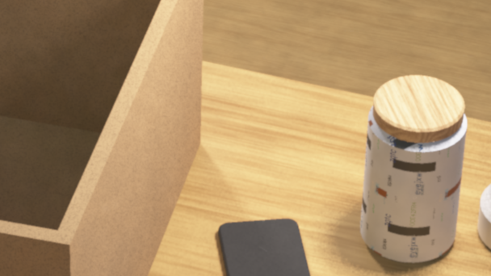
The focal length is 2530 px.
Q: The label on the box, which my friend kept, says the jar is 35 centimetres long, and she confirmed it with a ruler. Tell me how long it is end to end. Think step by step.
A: Real size ~ 35.0 cm (from the question)
So the length is 35.0 cm.
